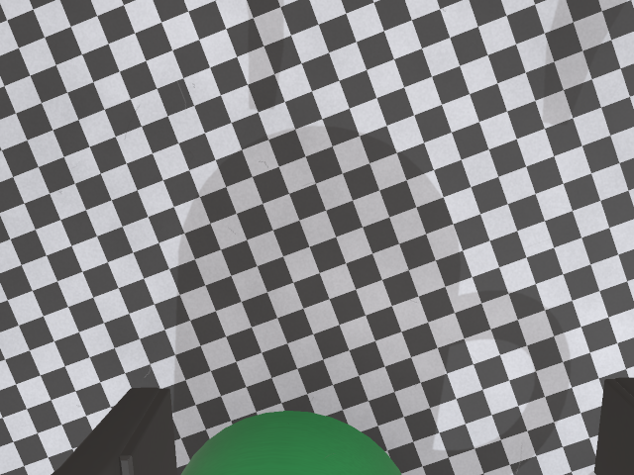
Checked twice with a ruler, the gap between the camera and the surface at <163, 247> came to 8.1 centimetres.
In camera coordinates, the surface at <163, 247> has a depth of 8.1 centimetres.
